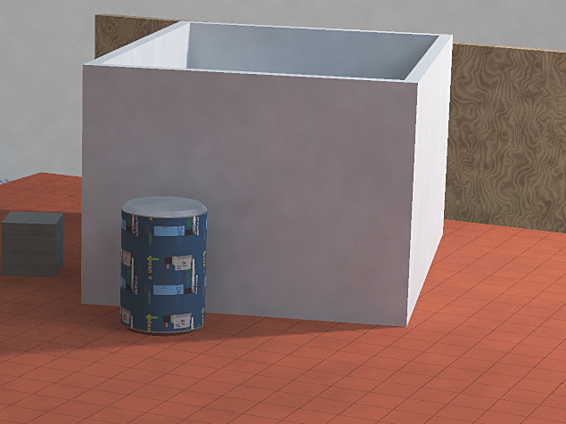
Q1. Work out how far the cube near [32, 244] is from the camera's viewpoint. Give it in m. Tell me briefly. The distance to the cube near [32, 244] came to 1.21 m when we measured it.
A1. Depth: 1.21 m.

